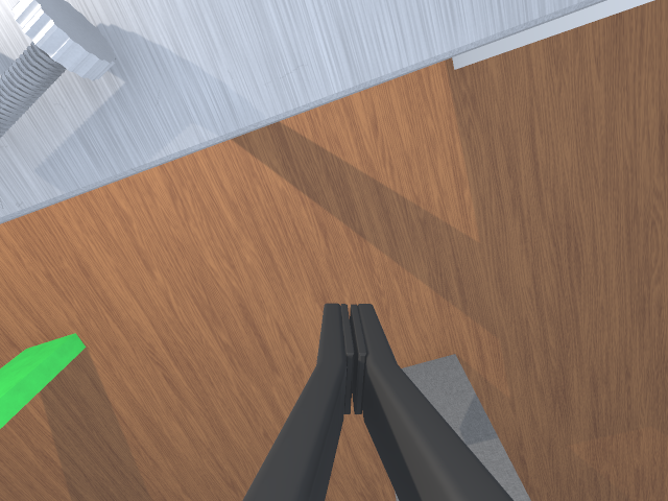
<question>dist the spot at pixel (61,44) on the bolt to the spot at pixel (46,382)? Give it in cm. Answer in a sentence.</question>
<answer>I get 141.3 cm.</answer>
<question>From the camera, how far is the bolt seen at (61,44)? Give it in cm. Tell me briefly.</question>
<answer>Approximately 11.5 cm.</answer>
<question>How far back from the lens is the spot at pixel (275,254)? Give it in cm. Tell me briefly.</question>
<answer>Roughly 118 cm from the viewpoint.</answer>
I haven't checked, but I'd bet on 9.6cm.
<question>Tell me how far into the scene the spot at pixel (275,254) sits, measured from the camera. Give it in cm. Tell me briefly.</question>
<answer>Depth: 118 cm.</answer>
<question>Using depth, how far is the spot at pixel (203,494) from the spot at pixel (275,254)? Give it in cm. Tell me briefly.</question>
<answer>Straight line: 128.5 cm.</answer>
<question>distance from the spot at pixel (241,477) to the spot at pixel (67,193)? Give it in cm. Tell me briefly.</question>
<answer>approx 180.5 cm</answer>
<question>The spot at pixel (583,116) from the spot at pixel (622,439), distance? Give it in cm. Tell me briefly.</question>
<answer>Roughly 142.3 cm.</answer>
